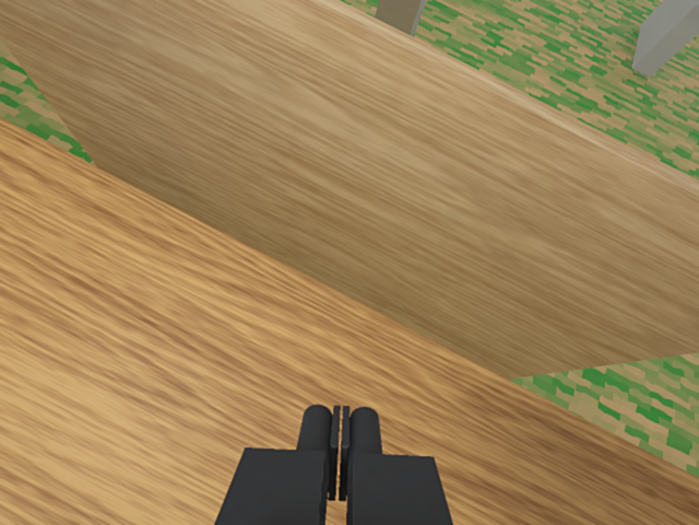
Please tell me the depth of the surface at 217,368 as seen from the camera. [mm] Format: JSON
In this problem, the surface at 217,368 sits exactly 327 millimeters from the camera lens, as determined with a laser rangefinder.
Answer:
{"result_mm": 327}
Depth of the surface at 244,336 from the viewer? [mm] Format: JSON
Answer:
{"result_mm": 340}
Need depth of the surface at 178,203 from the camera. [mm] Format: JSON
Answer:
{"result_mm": 960}
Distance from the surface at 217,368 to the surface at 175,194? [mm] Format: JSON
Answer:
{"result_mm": 709}
